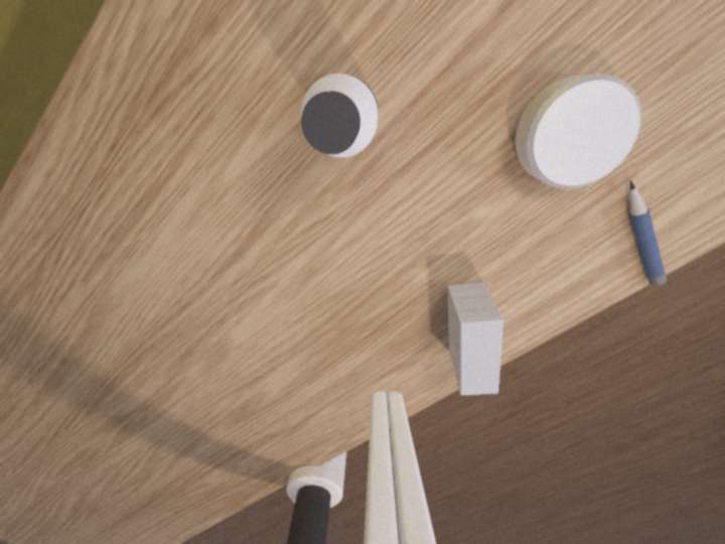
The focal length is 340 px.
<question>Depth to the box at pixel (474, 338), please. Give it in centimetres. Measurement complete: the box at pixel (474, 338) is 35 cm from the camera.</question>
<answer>35</answer>
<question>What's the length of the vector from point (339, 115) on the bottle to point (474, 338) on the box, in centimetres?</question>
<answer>25.9</answer>
